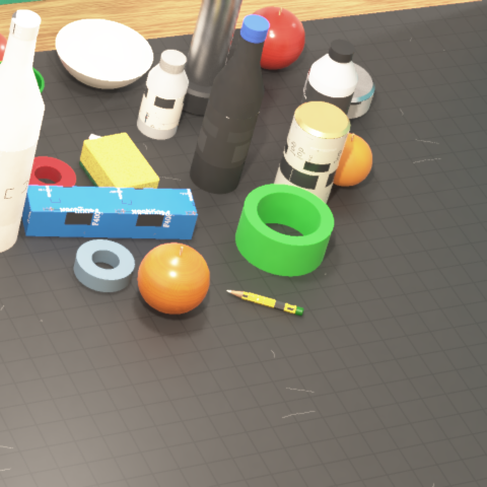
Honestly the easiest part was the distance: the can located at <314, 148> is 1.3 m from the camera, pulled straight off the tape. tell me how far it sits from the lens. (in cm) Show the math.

Depth ≈ 130.0 cm (your figure)
So the depth is 130.0 cm.
